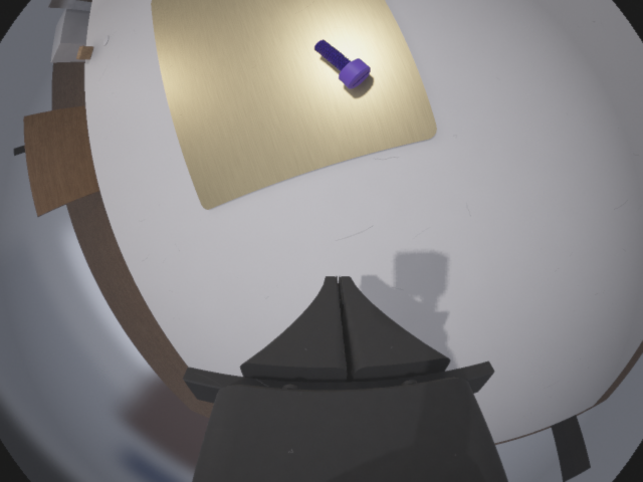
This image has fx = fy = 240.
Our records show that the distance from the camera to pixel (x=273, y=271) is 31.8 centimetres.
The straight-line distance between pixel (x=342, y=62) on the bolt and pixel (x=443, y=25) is 12.5 centimetres.
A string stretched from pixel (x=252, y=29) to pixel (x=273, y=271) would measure 31.9 centimetres.
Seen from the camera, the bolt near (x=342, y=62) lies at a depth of 17.4 centimetres.
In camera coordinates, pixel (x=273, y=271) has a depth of 31.8 centimetres.
